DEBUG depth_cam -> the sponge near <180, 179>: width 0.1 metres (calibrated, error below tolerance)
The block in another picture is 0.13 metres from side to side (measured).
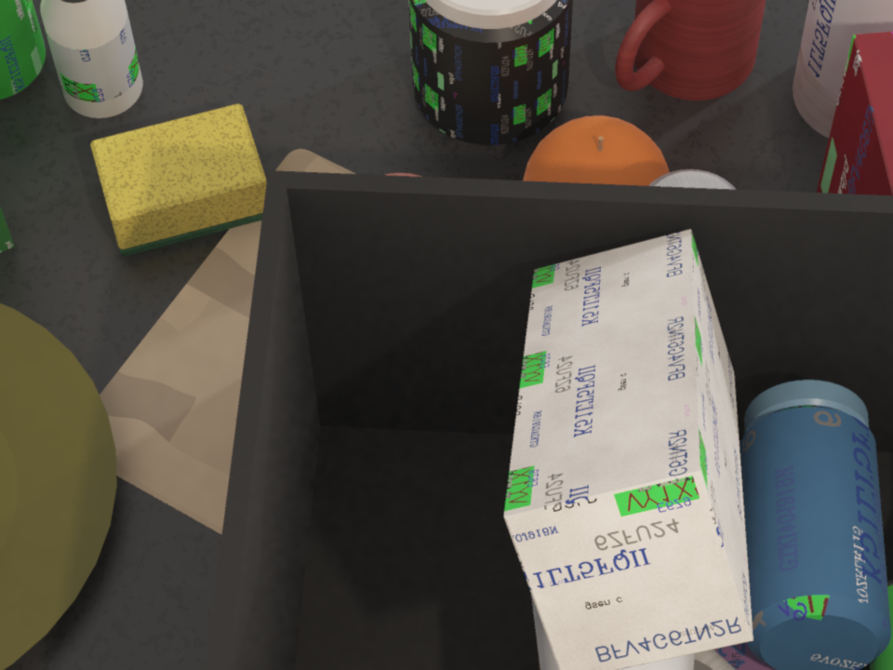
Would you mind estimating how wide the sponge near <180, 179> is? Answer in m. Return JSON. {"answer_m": 0.1}
